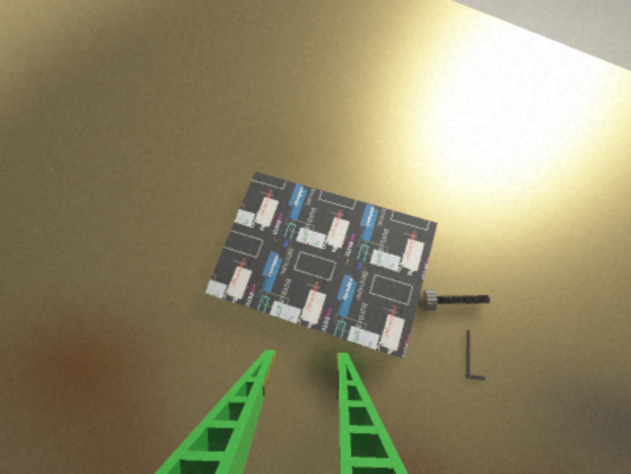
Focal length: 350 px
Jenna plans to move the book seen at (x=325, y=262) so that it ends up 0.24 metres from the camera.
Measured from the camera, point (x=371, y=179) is 0.356 metres away.
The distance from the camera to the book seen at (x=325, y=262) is 0.317 metres.
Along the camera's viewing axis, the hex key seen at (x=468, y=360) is 0.297 metres out.
